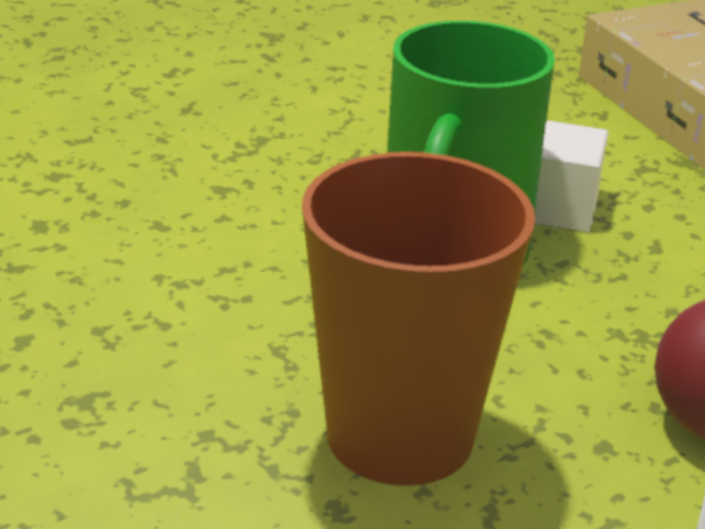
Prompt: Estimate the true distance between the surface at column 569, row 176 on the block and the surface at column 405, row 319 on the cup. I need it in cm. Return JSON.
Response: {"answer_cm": 22.1}

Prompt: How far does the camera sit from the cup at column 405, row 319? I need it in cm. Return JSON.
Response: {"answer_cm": 44.9}

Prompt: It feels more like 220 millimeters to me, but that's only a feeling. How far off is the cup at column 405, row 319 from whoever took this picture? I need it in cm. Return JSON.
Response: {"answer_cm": 44.9}

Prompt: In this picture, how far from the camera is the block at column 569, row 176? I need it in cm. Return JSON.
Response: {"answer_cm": 64.4}

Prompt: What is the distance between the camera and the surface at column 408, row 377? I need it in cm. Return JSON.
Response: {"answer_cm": 46.6}

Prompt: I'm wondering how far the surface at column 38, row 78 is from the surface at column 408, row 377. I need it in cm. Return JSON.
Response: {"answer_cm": 39.6}

